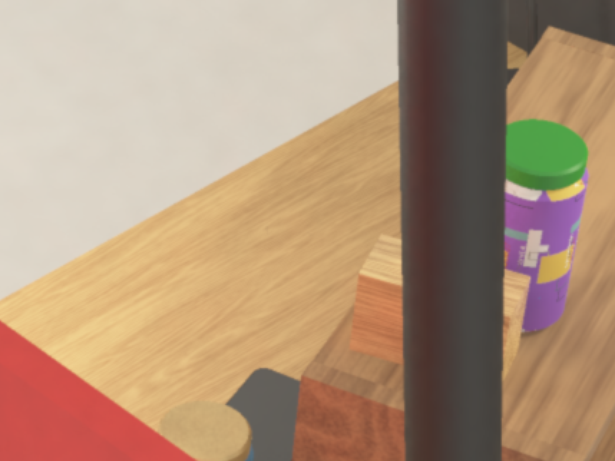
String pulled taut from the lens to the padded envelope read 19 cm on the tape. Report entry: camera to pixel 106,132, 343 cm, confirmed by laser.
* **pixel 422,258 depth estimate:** 143 cm.
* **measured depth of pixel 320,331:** 207 cm.
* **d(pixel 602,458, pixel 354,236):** 32 cm.
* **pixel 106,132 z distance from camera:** 343 cm.
